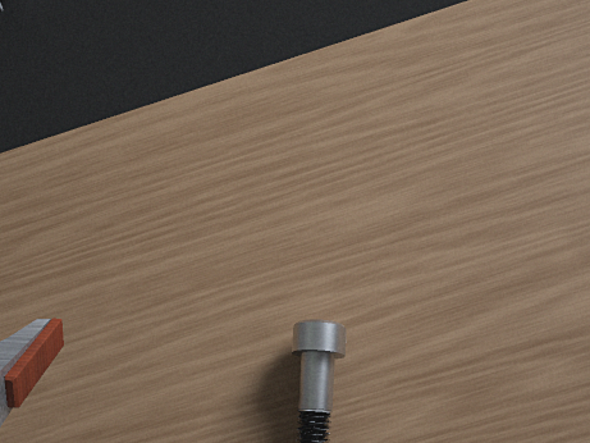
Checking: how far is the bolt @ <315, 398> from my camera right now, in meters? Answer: 0.142
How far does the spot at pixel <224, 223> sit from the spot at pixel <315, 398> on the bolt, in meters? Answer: 0.054
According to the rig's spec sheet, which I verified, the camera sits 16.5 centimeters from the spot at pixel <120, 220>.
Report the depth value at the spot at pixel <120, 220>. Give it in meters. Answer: 0.165
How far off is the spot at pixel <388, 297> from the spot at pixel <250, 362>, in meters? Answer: 0.035
